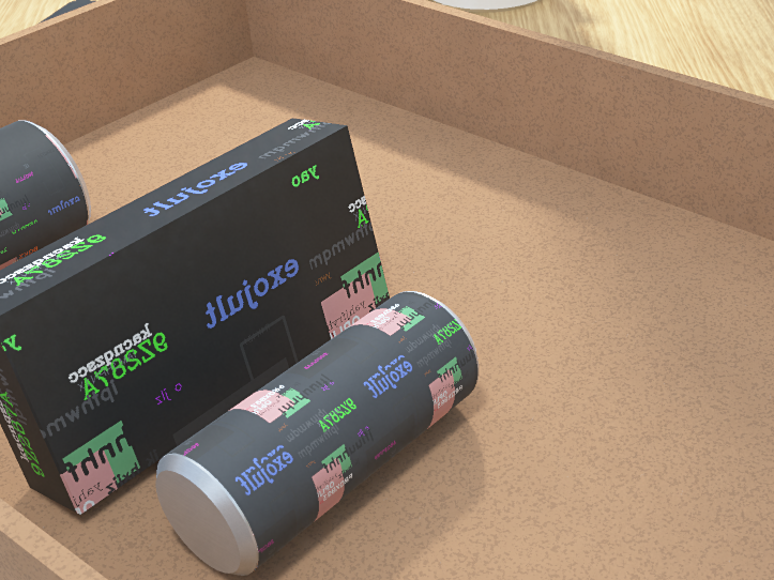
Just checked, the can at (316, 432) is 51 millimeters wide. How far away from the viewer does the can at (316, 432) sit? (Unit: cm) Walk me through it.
True size = 5.1 cm (your figure)
Edge pixels: (281, 374), (359, 483)
Size in the image = sqrt((359 - 281)**2 + (483 - 374)**2) = 134 px
Focal length ~ 1180 px
Depth = focal length * true size / size in the image = 1180 * 5.1 / 134 = 44.9 cm
